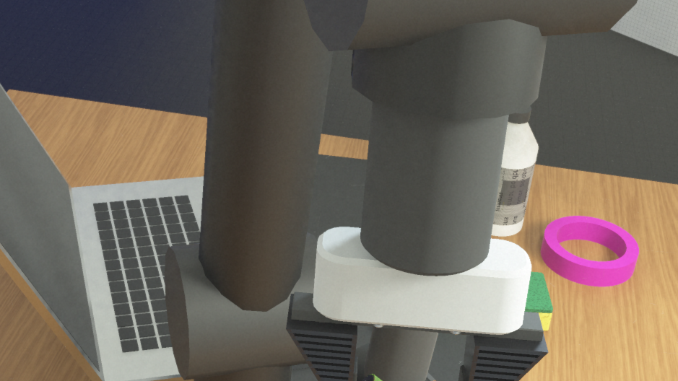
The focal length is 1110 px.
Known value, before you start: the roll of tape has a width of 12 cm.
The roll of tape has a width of 12 cm.
